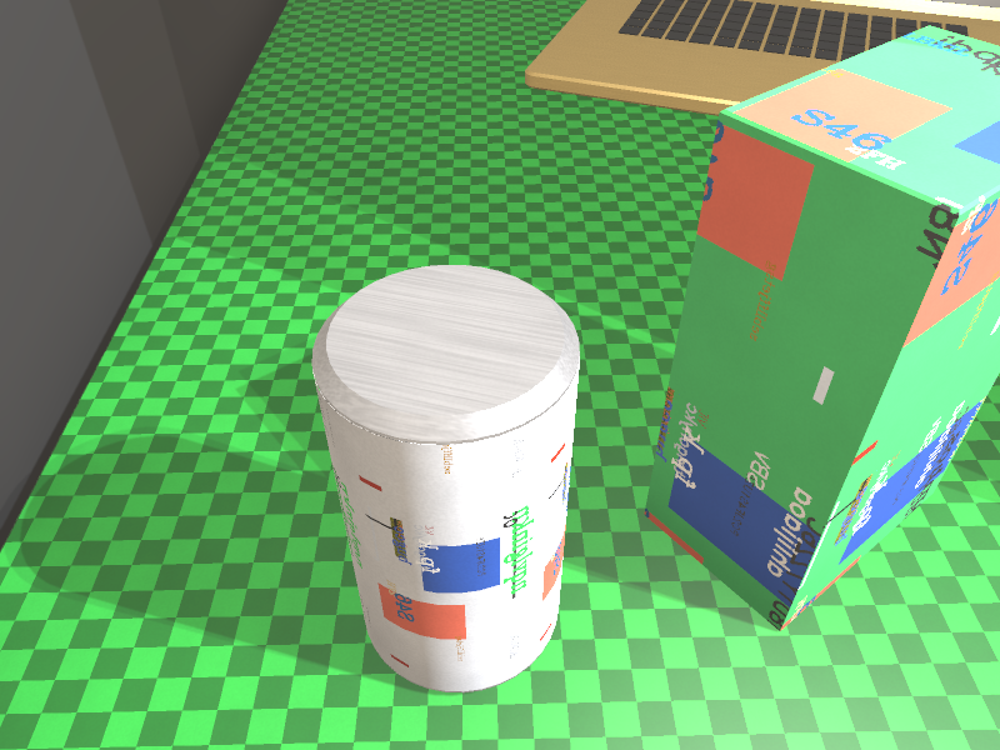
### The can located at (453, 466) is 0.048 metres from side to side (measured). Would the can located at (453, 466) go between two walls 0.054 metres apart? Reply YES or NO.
YES.

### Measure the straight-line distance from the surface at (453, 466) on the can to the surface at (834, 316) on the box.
0.08 metres.

